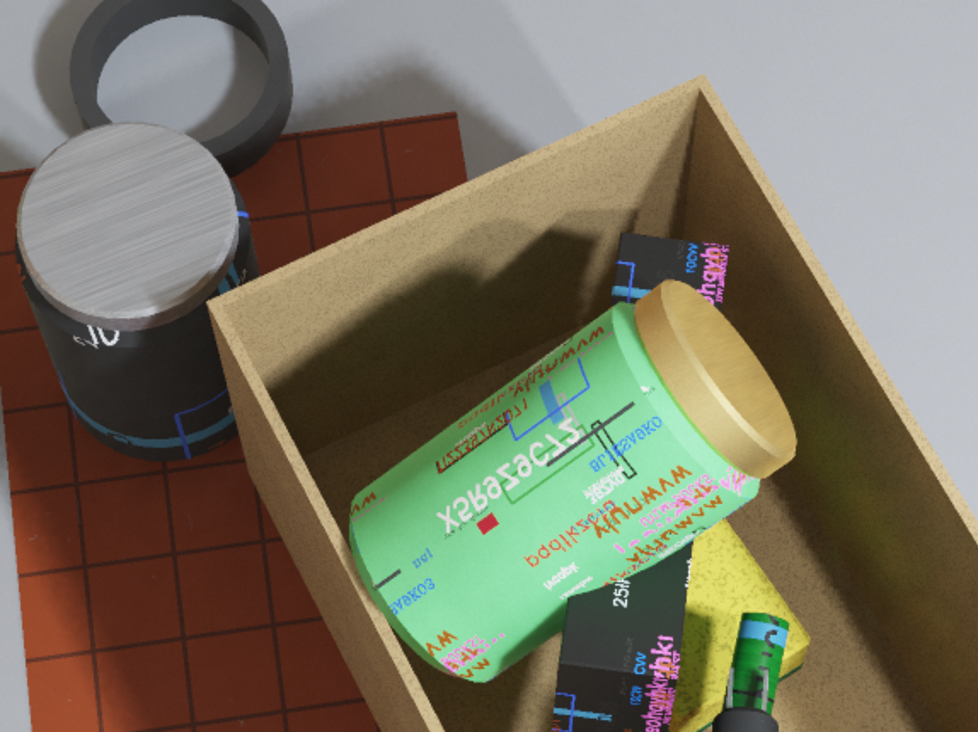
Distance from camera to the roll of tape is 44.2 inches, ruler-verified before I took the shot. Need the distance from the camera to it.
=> 44.2 inches
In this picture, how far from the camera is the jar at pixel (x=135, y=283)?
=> 37.5 inches
